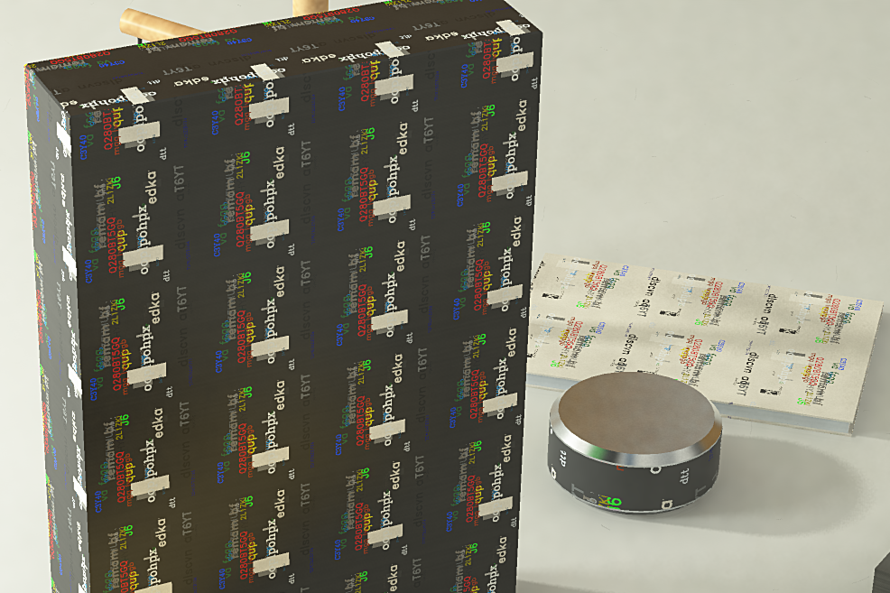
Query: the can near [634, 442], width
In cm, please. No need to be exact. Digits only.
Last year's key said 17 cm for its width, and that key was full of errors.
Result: 8
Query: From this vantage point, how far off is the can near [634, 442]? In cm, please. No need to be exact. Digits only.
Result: 142
